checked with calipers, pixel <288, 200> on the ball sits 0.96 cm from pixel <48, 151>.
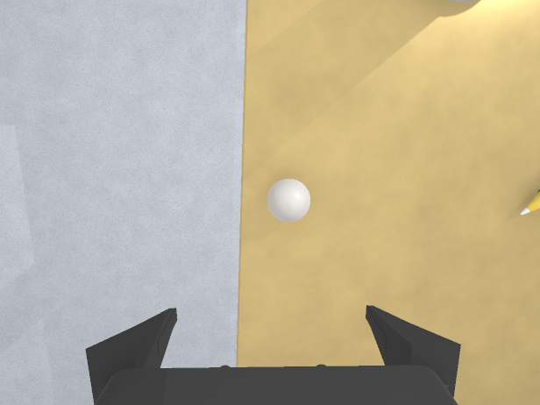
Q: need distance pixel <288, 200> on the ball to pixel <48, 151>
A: That 0.96 cm doesn't fit this picture. I'd estimate 0.956 m.
